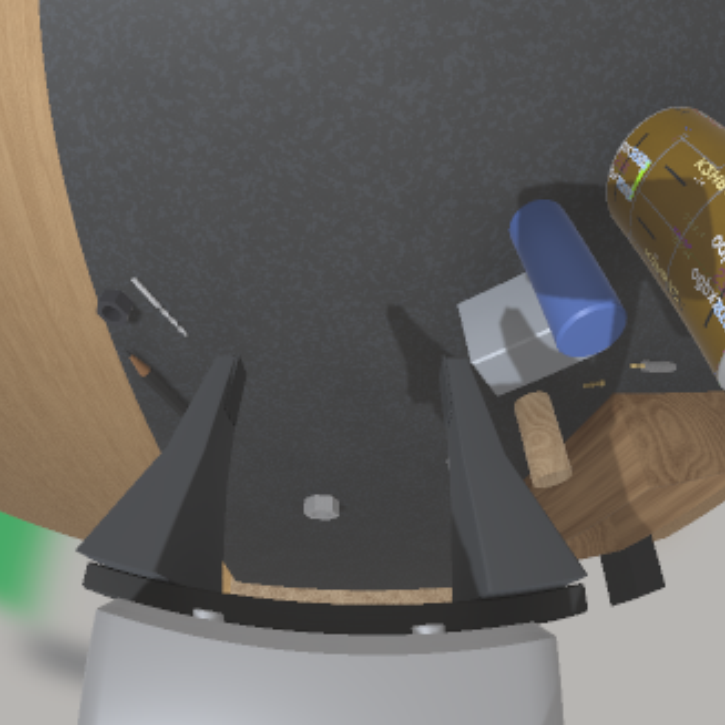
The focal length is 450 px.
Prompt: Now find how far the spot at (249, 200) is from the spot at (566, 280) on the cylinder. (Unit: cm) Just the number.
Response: 13.7

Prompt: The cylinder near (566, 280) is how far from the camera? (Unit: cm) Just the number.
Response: 15.2

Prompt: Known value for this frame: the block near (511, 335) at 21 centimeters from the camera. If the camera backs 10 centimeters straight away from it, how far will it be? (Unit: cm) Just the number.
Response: 31

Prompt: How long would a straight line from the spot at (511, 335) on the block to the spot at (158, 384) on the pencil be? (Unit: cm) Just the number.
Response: 23.2

